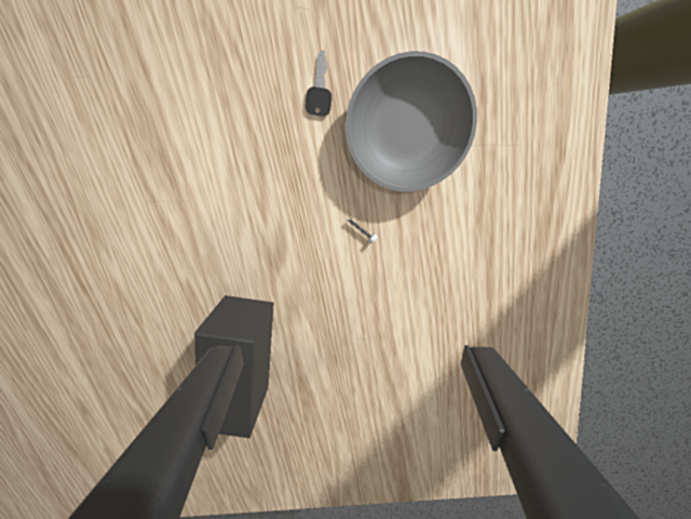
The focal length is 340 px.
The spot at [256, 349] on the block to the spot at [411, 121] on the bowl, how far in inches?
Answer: Close to 8.8 in.
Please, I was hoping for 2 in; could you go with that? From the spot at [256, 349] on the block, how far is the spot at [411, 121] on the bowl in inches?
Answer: It's about 8.8 in.
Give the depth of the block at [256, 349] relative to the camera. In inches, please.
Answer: Roughly 11.2 in from the viewpoint.
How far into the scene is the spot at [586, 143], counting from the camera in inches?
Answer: Depth: 10.6 in.
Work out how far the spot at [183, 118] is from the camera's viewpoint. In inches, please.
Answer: Its depth is about 10.9 in.
